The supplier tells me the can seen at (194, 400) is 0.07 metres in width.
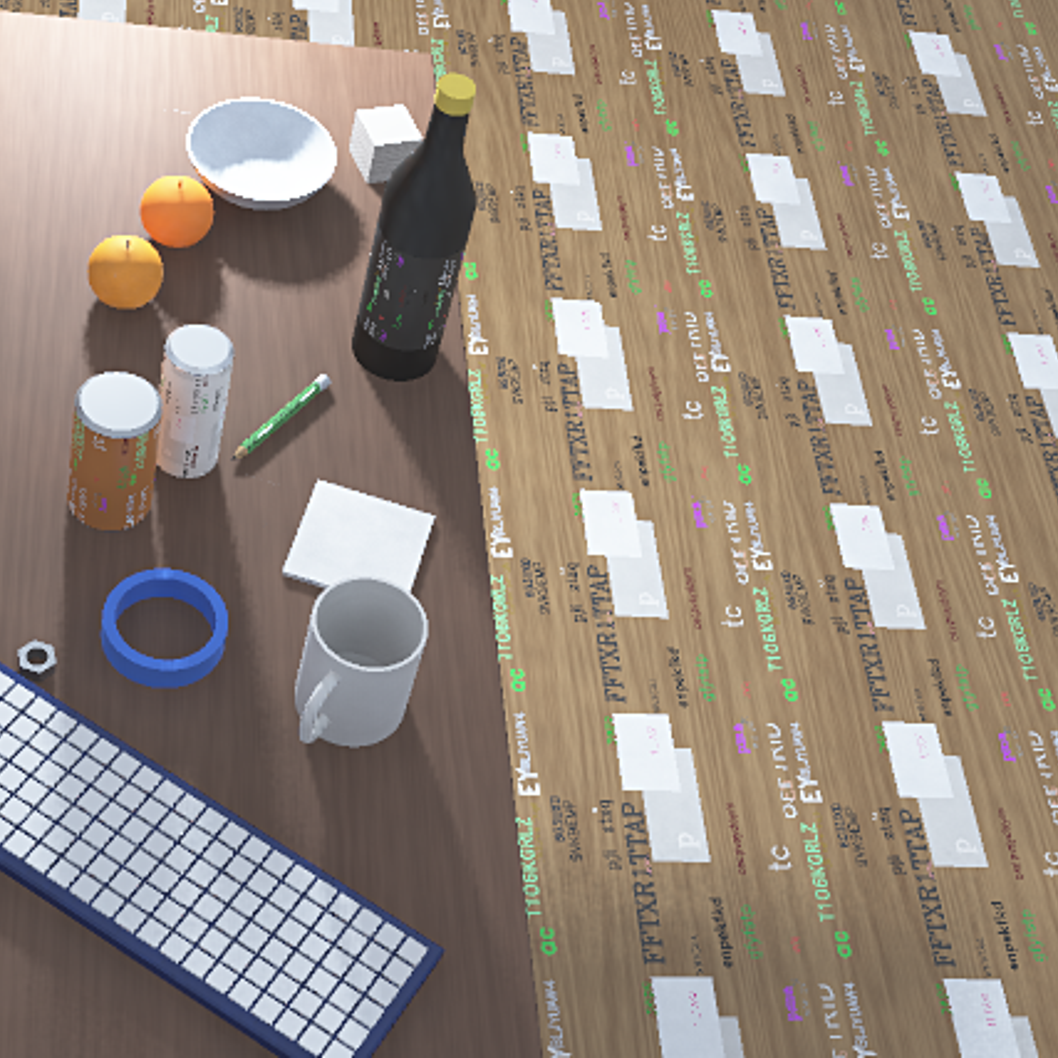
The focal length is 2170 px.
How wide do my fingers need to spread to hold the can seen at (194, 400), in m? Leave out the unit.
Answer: 0.07
